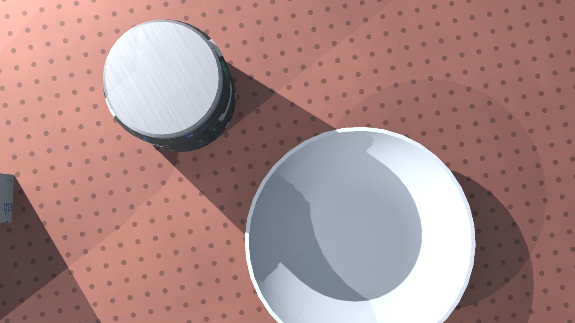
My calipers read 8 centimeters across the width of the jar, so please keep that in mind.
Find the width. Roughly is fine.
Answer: 8 centimeters
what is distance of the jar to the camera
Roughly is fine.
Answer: approximately 59 centimeters
